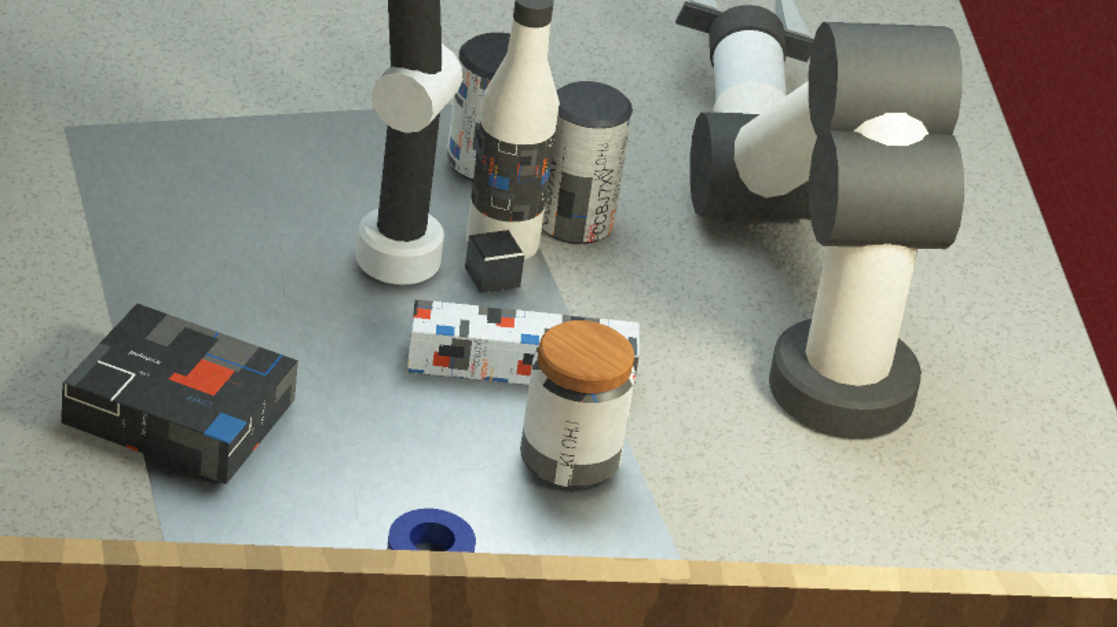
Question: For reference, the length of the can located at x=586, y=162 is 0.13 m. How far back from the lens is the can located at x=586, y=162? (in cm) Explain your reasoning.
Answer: Real span = 13.0 cm (as stated)
Edge pixels: (579, 244), (596, 83)
Span in the image = sqrt((596 - 579)**2 + (244 - 83)**2) = 162 px
Focal length ~ 2880 px
Depth = focal length * real span / span in the image = 2880 * 13.0 / 162 = 231.1 cm
